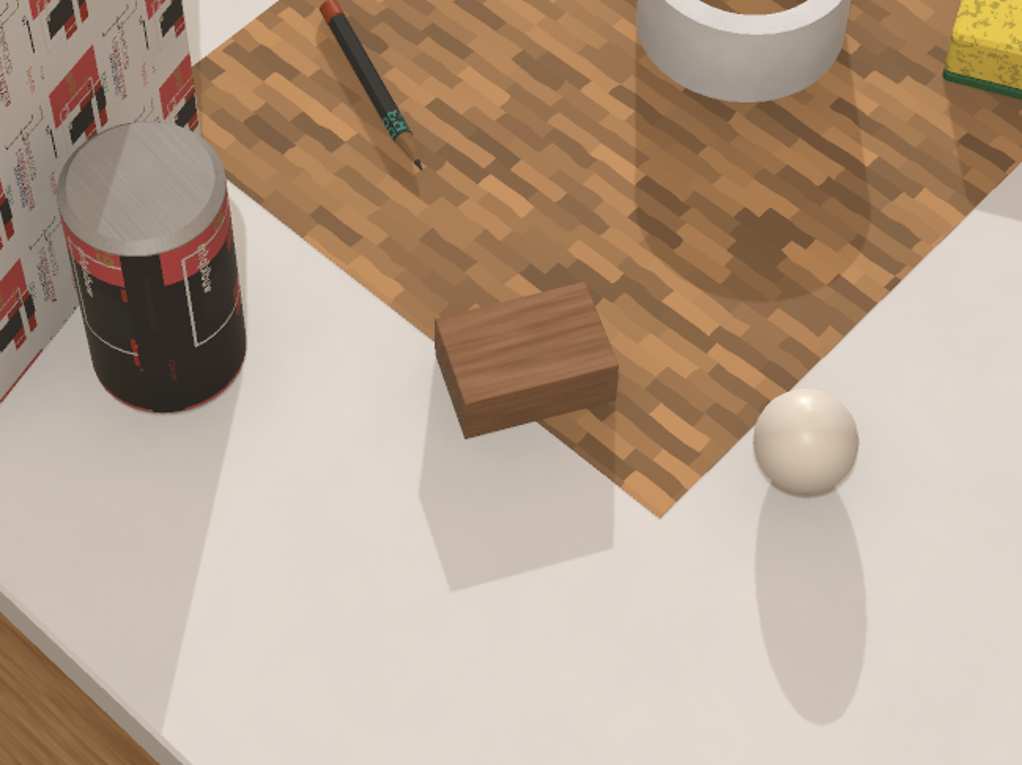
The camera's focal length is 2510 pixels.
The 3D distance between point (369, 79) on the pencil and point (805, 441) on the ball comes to 0.281 m.
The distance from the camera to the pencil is 1.155 m.
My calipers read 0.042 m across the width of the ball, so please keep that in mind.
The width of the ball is 0.042 m.
